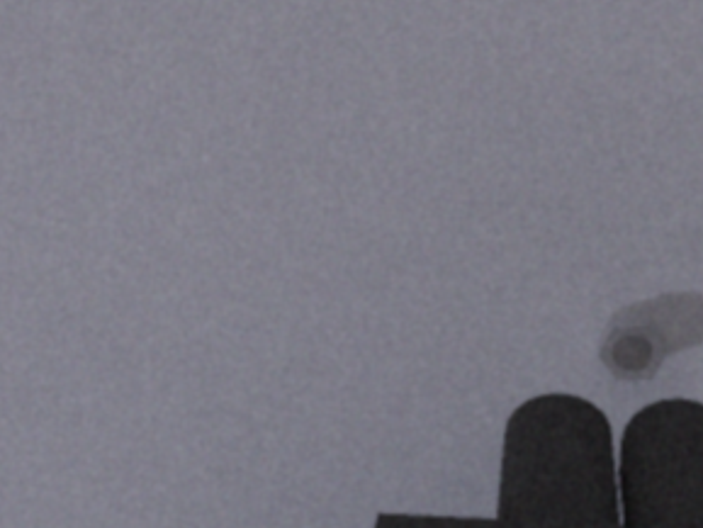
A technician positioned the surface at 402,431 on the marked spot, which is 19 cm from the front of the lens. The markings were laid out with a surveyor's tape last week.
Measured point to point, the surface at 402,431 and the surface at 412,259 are 4 cm apart.
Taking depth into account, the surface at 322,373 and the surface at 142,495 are 6 cm apart.
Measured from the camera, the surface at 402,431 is 19 cm away.
